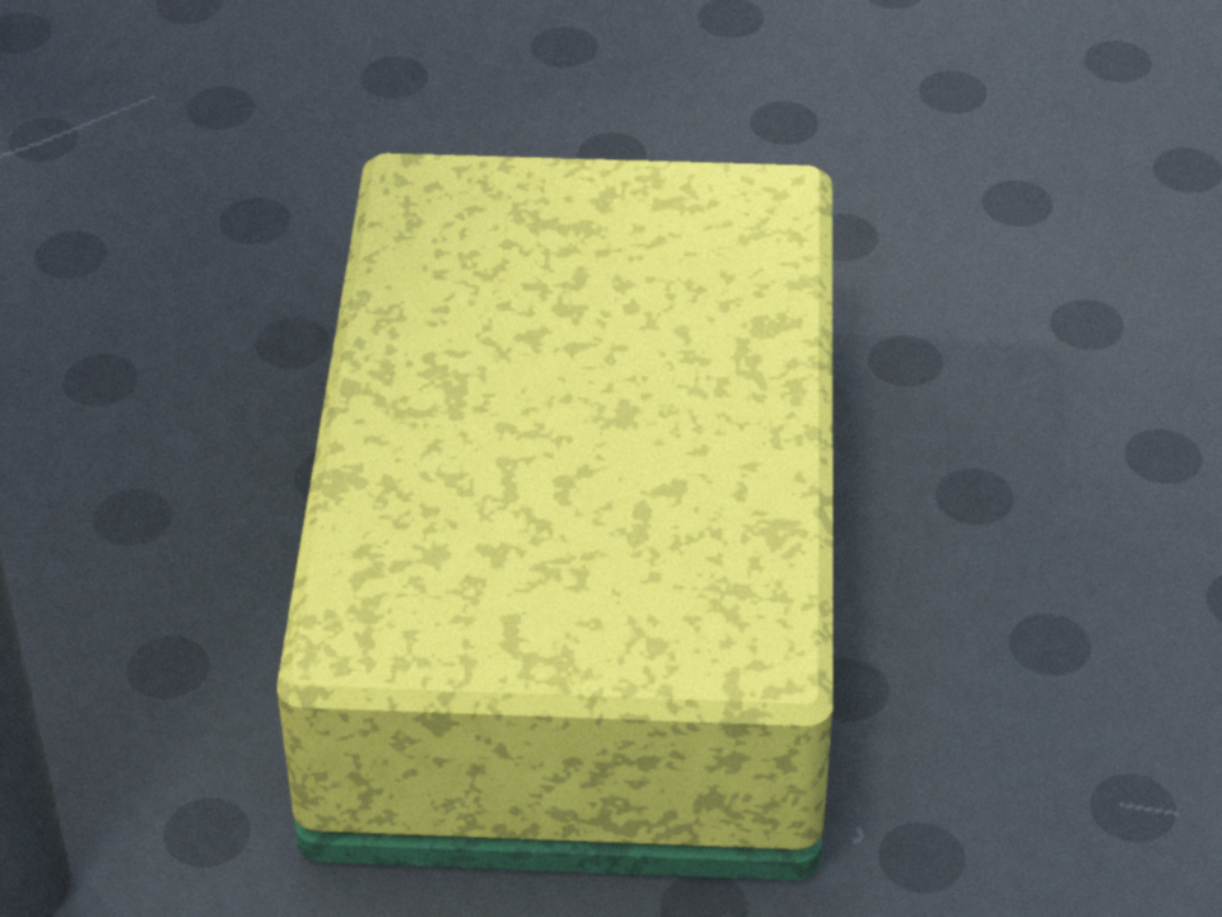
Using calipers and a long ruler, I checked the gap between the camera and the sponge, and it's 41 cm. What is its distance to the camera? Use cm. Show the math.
Distance from the camera ≈ 41.0 cm (from the question)
No estimate is needed, so the answer is 41.0 cm.
